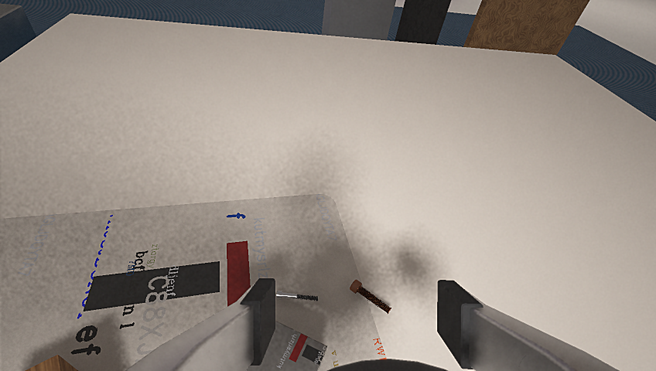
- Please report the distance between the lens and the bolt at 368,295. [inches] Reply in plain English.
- Its depth is about 9.5in.
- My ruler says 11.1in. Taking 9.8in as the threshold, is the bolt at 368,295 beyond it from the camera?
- Yep.
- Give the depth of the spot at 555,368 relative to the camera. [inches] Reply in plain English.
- Depth: 4.1in.
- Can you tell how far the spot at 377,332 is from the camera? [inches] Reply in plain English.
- It's 10.5in away.
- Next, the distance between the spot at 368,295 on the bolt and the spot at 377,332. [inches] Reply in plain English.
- I get 1.2in.
